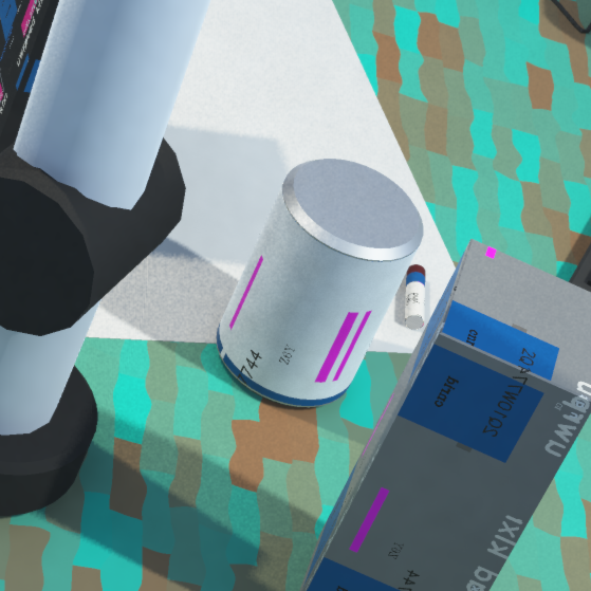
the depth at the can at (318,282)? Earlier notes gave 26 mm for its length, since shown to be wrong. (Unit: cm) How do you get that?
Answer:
Real size ≈ 12.7 cm
Edges: (261, 396), (373, 169)
Size in the image = sqrt((373 - 261)^2 + (396 - 169)^2) = 253 px
Focal length ≈ 2670 px
Depth = focal length * real size / size in the image = 2670 * 12.7 / 253 = 134.0 cm
